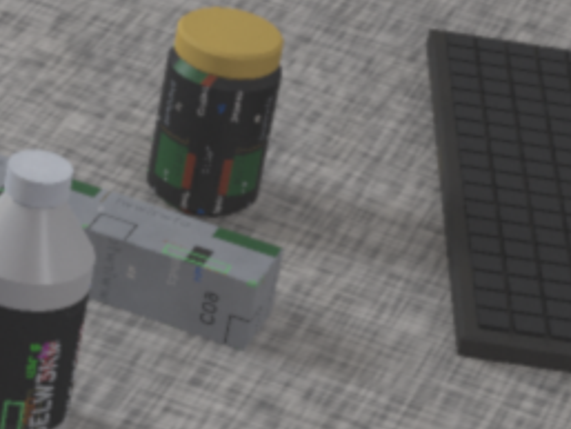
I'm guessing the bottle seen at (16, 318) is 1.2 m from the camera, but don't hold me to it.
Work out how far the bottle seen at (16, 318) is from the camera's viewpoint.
Approx. 1.43 m
